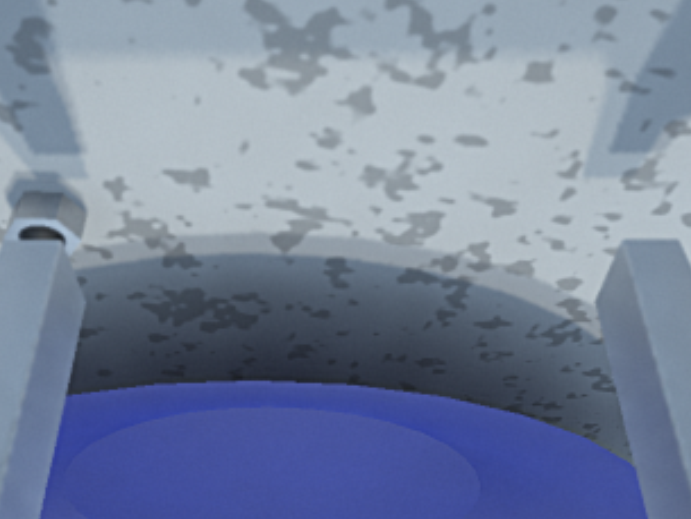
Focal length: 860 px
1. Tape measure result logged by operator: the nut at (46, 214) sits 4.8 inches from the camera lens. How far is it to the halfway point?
2.4 inches
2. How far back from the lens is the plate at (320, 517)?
8.9 inches
